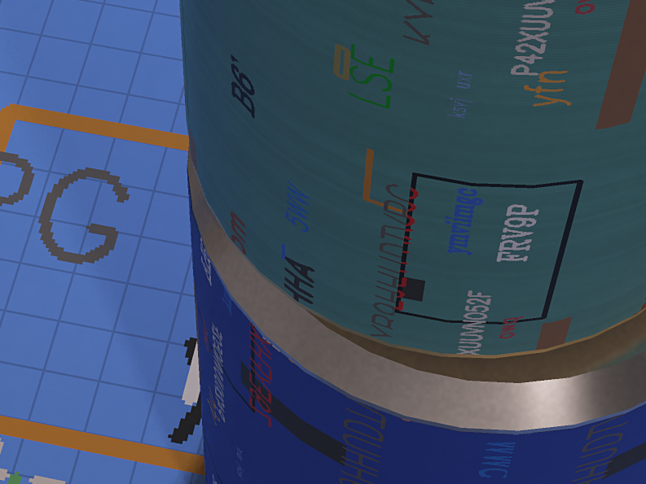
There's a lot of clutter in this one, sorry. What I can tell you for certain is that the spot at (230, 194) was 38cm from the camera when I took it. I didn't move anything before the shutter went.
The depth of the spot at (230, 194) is 38cm.
